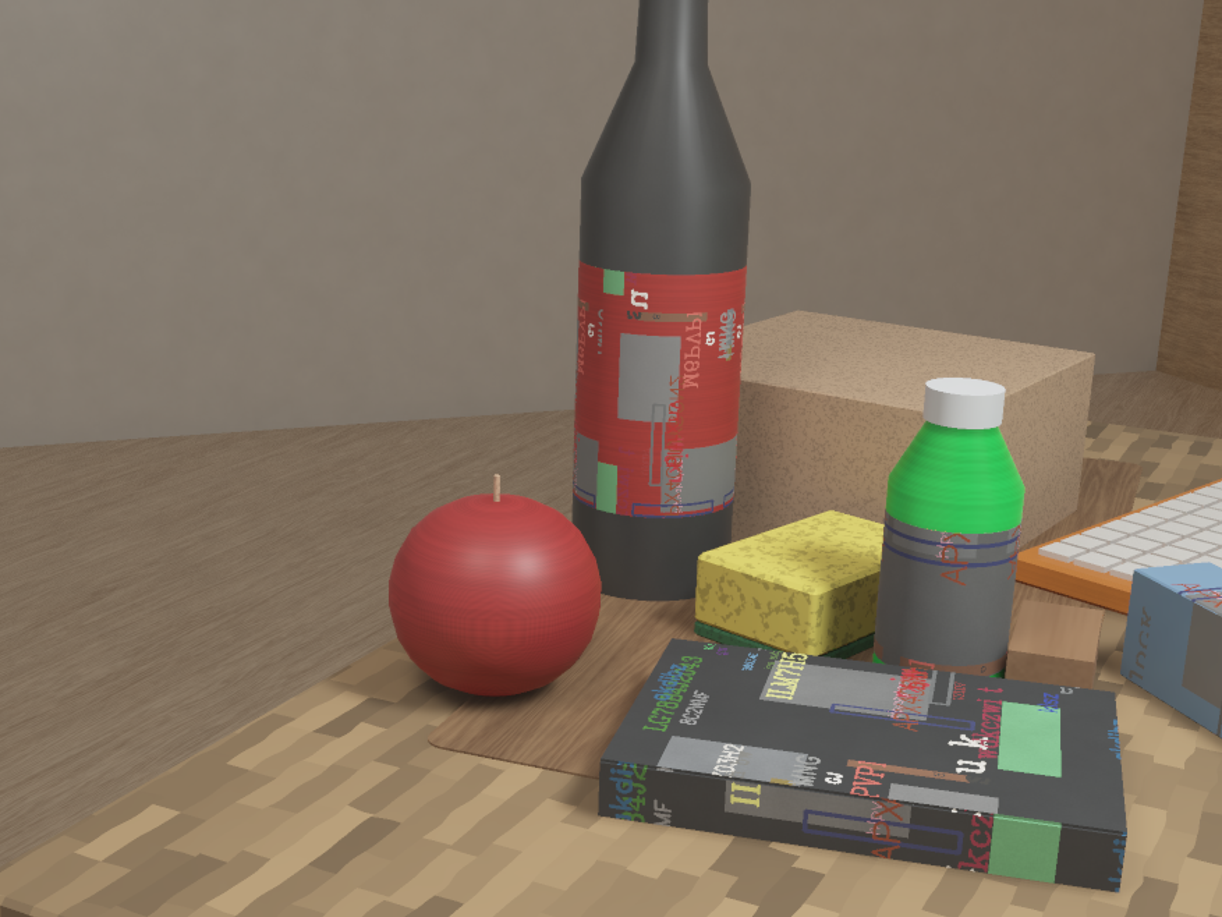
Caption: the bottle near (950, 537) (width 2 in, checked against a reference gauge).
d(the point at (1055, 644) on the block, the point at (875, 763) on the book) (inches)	5
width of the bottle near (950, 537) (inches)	2
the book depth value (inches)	23
